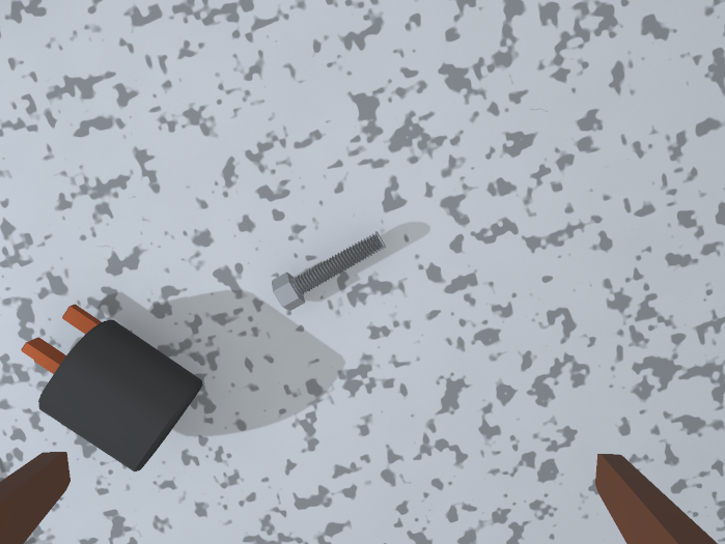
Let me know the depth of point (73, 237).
23.8 cm.
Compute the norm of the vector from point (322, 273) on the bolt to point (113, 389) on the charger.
8.7 cm.
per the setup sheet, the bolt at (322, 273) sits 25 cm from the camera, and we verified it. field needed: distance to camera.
25 cm.
